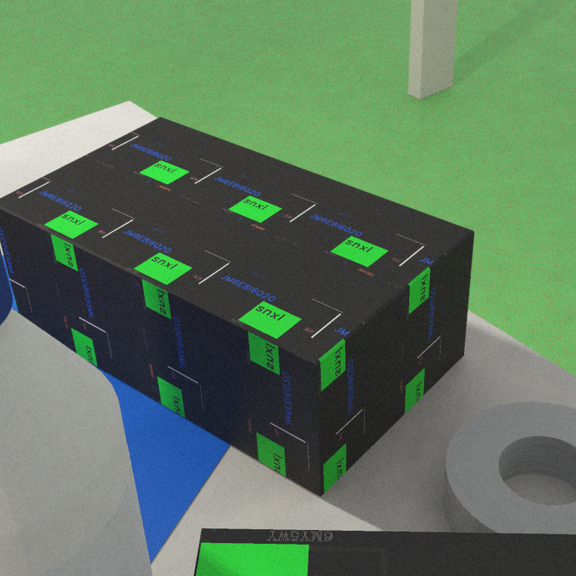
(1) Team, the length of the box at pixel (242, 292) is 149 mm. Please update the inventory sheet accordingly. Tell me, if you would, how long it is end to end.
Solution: 149 mm
